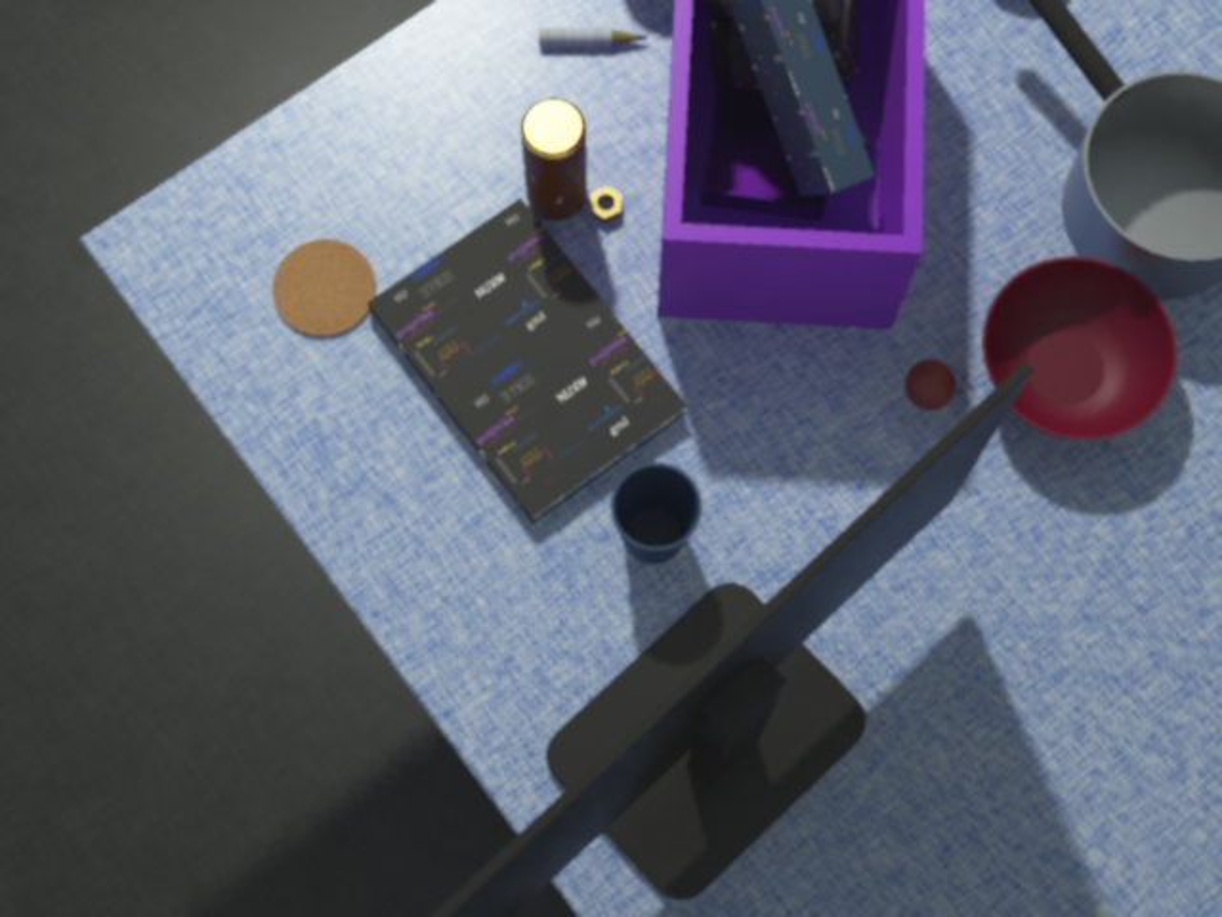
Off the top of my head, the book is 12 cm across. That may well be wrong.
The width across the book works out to 16 cm.
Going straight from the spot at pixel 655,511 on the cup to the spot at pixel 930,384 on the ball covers 25 cm.
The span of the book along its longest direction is 24 cm.
